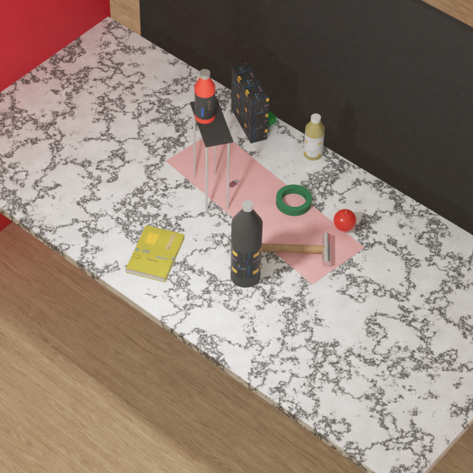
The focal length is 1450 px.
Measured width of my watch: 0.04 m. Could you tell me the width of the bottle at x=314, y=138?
0.06 m.
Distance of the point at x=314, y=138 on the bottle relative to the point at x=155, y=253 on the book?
0.63 m.
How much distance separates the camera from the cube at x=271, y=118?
4.62 m.
